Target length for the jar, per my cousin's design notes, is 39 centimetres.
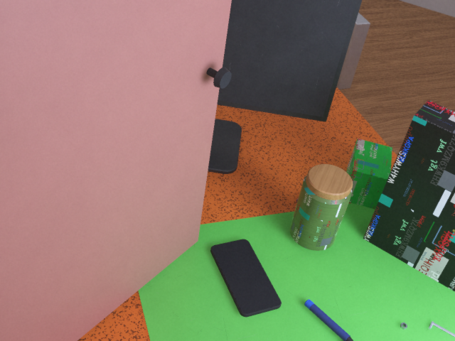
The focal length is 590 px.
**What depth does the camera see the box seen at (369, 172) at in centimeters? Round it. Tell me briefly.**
I'd estimate 109 centimetres.

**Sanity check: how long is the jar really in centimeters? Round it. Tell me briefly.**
15 centimetres.

